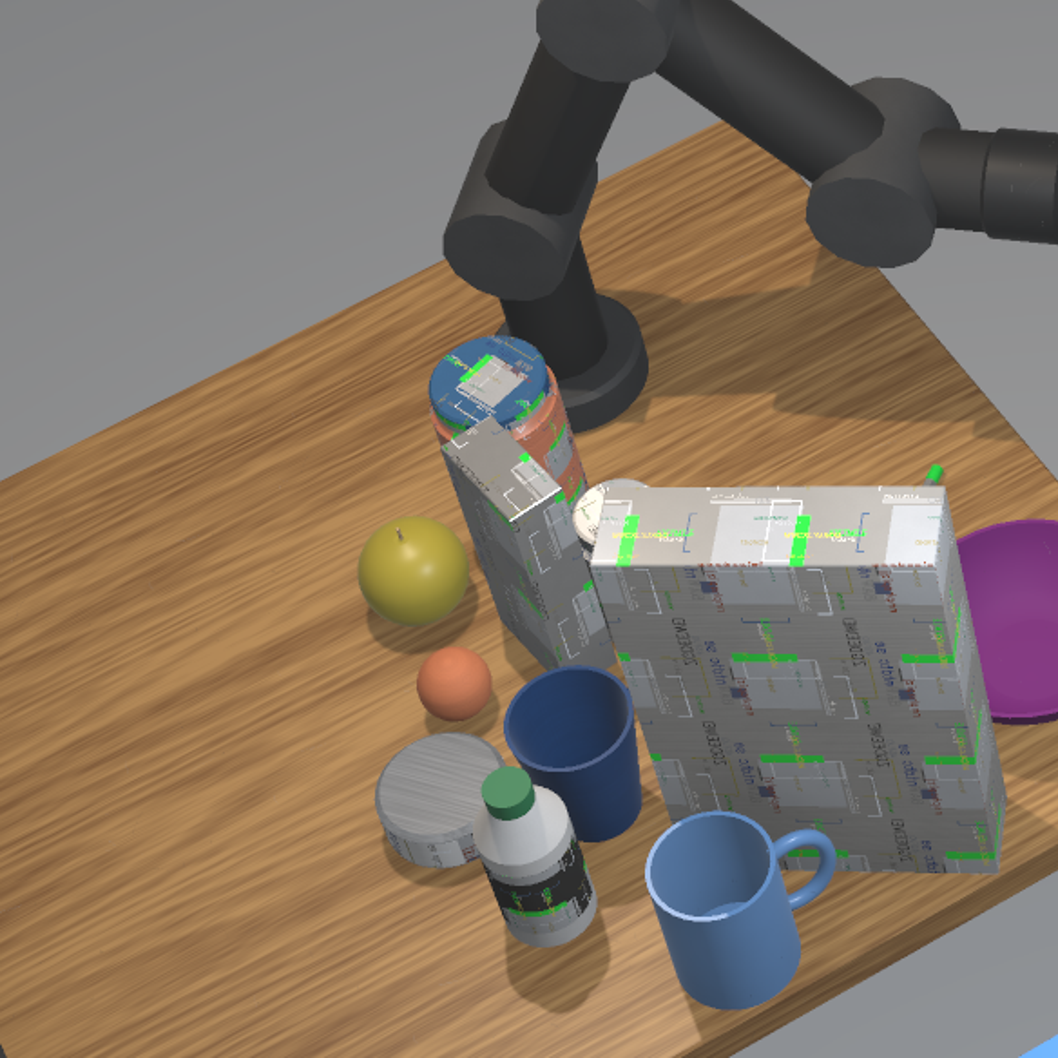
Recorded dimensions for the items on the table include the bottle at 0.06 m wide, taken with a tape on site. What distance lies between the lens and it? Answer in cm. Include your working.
Actual size ~ 6.0 cm (from the question)
Edges: (486, 873), (577, 838)
Size in the image = sqrt((577 - 486)**2 + (873 - 838)**2) = 97 px
Focal length ~ 3730 px
Depth = focal length * actual size / size in the image = 3730 * 6.0 / 97 = 230.7 cm
